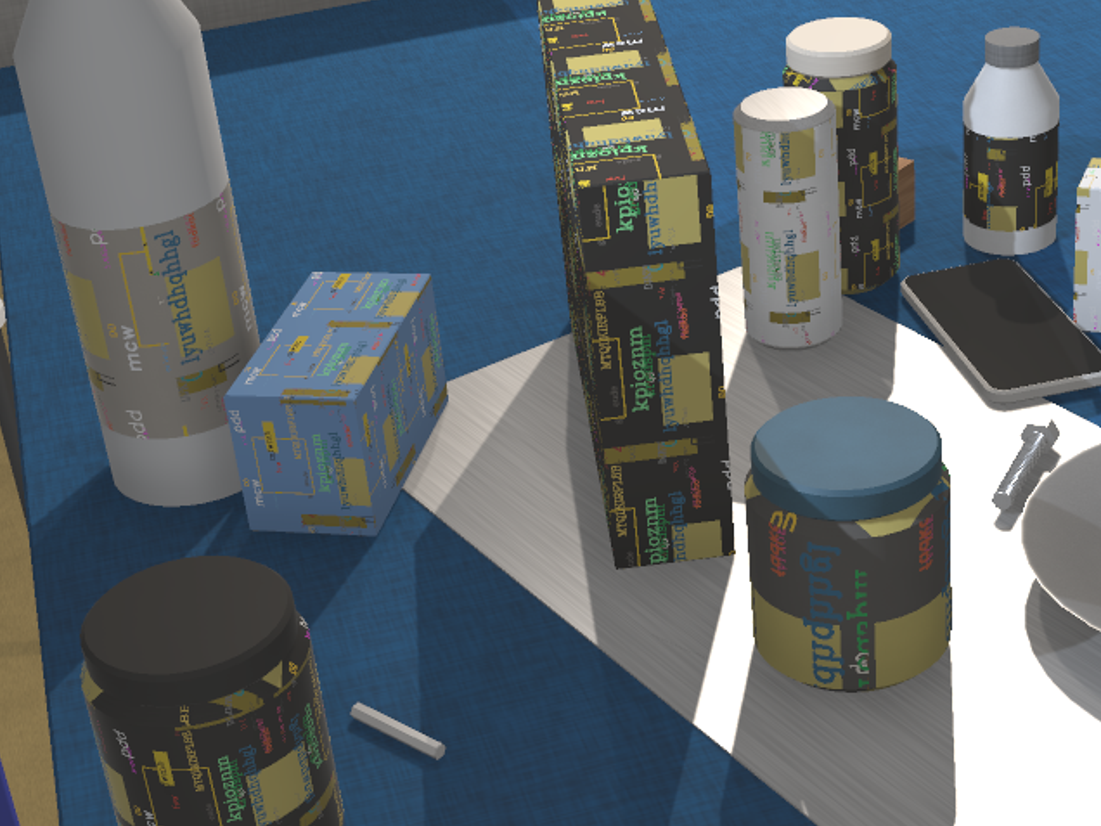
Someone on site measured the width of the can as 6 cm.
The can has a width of 6 cm.
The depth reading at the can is 128 cm.
